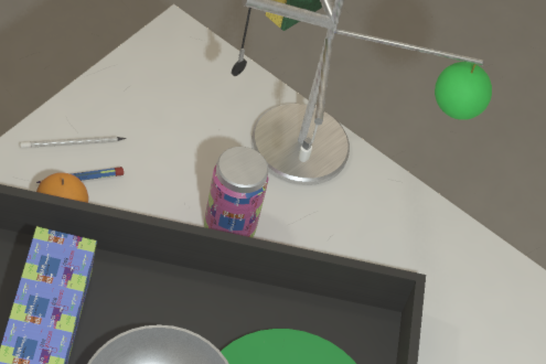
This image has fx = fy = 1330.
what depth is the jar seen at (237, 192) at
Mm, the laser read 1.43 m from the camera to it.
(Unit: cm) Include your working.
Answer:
Distance from the camera = 143.0 cm, as given
No estimate is needed, so the answer is 143.0 cm.
